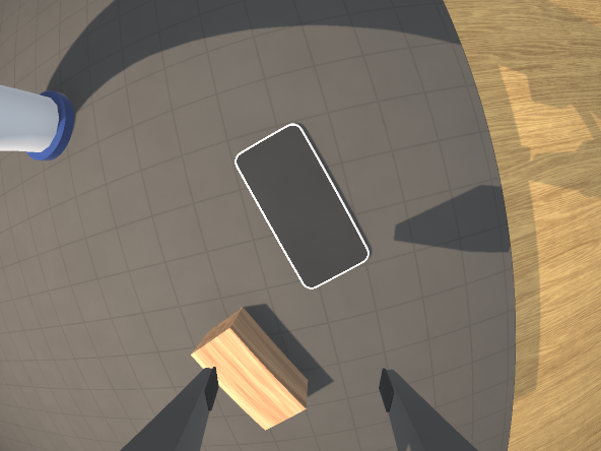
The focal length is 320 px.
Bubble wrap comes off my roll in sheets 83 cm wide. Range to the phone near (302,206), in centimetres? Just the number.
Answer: 30.5
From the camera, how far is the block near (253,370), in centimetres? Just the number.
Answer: 27.9
